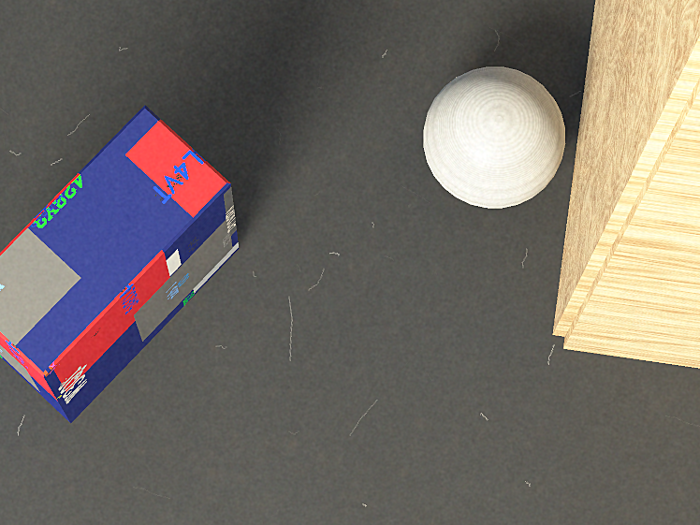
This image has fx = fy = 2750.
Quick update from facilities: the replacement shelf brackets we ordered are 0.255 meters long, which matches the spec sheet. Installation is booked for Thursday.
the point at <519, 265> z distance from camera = 0.784 meters.
